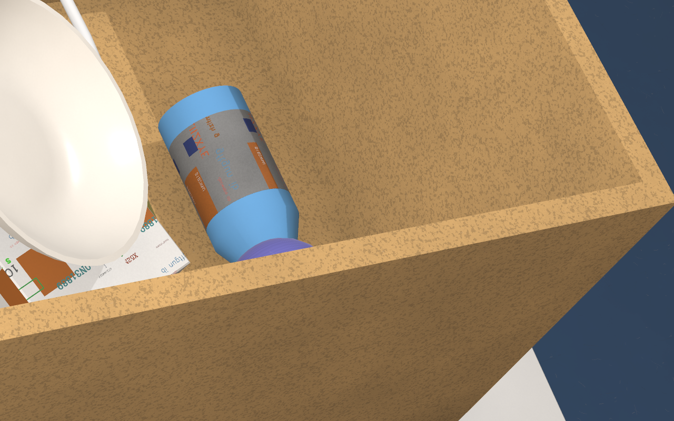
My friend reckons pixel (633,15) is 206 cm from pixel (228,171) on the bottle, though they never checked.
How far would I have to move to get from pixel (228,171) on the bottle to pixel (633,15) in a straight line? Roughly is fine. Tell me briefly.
About 169 cm.
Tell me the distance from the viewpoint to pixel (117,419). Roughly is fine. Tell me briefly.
It's roughly 114 cm from the lens.
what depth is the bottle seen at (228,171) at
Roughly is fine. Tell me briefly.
Depth: 133 cm.
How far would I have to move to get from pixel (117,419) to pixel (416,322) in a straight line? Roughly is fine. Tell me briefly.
Around 15 cm.
